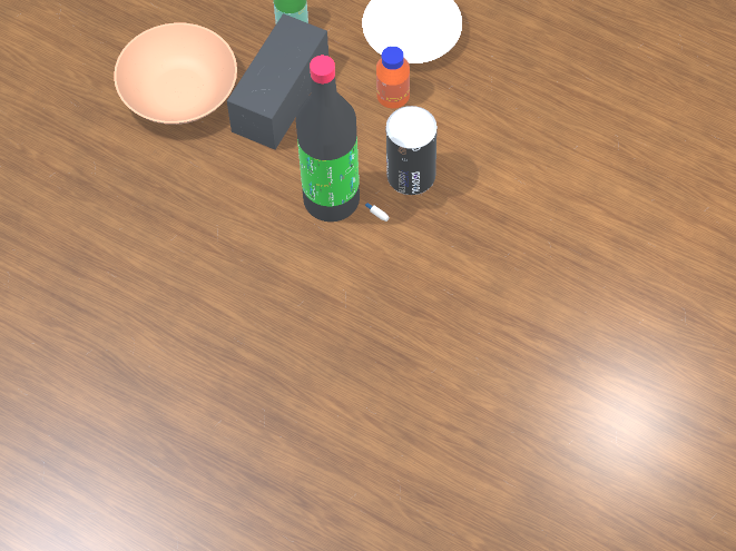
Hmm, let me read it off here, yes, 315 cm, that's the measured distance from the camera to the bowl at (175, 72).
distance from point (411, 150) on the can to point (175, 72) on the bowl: 49 cm
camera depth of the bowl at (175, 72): 315 cm
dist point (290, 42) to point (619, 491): 93 cm
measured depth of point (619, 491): 276 cm
